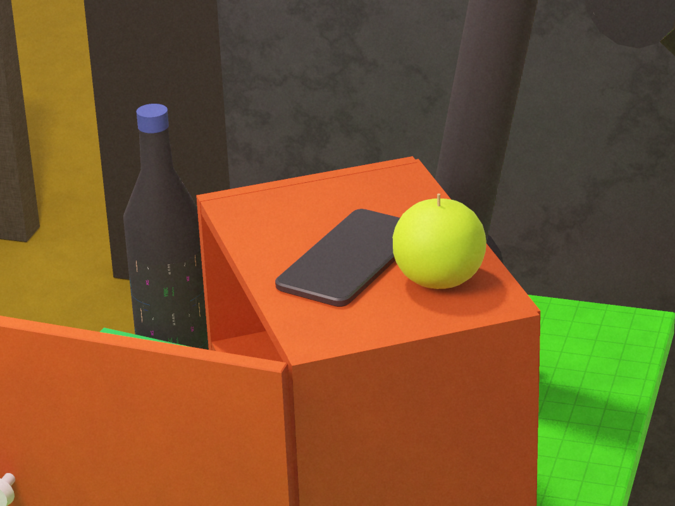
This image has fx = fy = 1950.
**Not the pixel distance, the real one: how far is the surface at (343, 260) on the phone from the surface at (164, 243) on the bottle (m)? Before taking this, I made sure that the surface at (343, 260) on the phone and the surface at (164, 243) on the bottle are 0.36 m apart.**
0.36 m

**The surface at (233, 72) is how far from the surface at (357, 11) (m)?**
0.18 m

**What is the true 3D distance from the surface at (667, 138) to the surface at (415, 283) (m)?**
0.7 m

